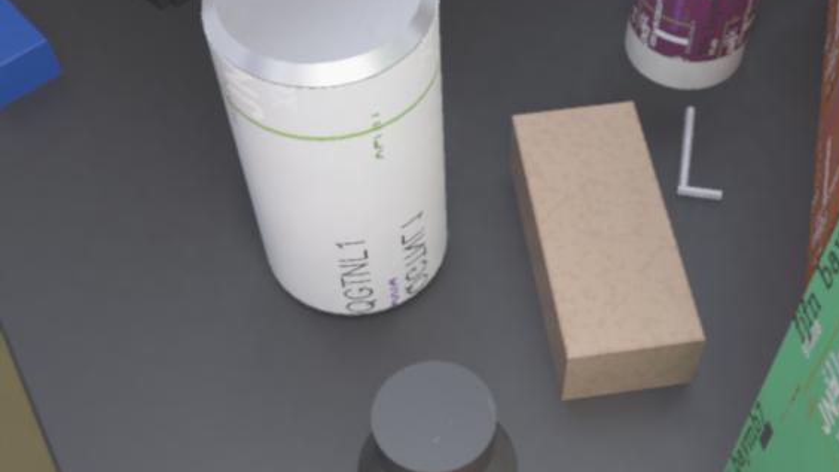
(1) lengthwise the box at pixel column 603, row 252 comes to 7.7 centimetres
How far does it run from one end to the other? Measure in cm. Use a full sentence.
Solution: Along its longest axis, the box at pixel column 603, row 252 measures 7.7 centimetres.
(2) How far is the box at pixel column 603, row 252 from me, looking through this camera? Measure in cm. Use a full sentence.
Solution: The distance between the lens and the box at pixel column 603, row 252 is 27.4 centimetres.
